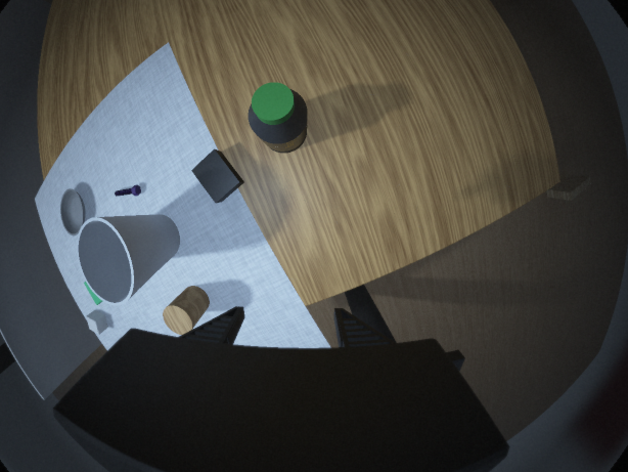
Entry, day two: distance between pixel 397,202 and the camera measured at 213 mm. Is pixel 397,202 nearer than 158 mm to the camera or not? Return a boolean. False
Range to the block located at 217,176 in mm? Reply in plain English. The camera is 185 mm from the block located at 217,176.
